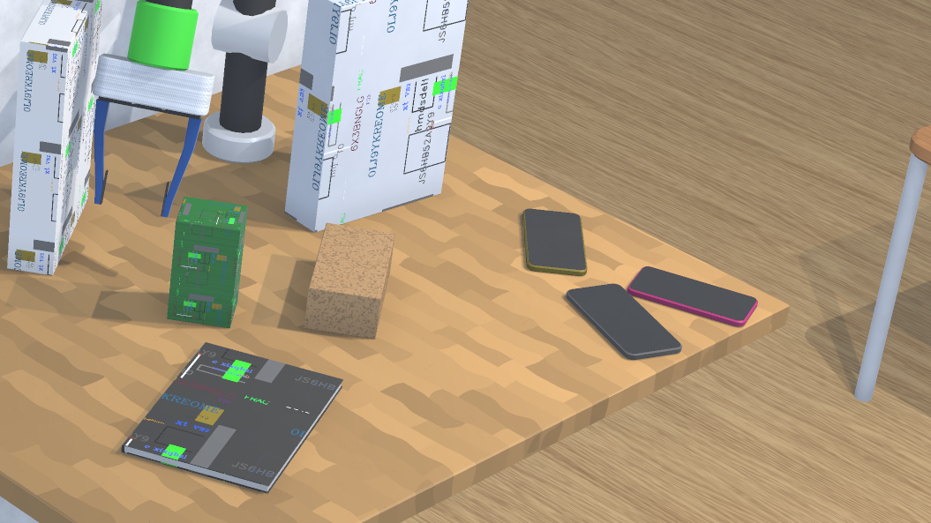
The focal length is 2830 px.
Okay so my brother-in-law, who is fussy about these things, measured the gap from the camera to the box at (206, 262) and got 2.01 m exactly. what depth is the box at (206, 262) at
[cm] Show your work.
Depth = 201.0 cm (given)
Answer: 201.0 cm
